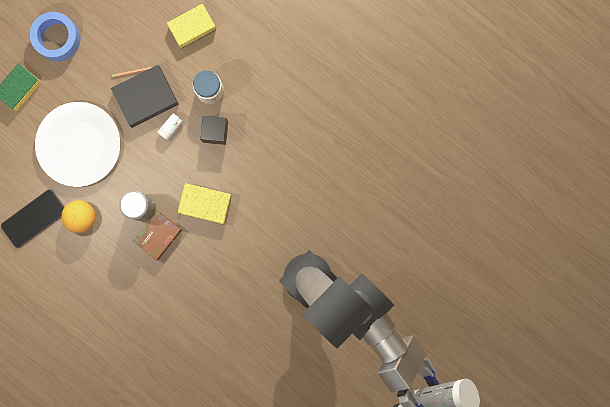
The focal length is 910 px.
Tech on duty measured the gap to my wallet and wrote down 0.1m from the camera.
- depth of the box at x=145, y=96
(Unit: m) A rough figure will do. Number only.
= 2.2
